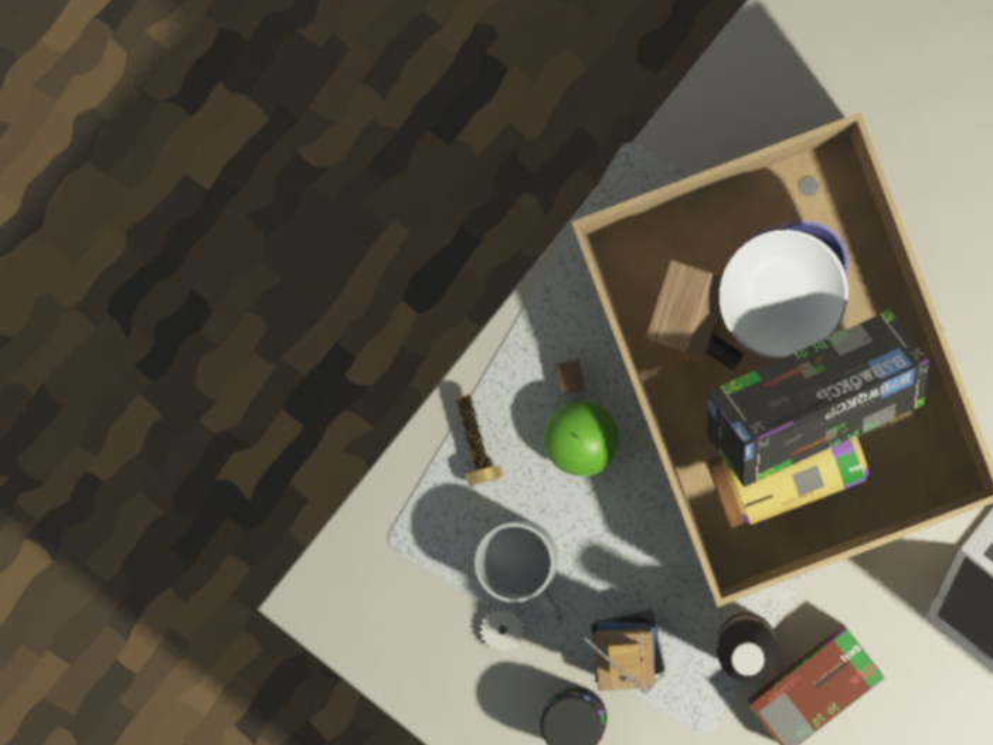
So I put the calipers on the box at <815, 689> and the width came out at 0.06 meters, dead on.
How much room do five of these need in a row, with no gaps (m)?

0.3 meters.

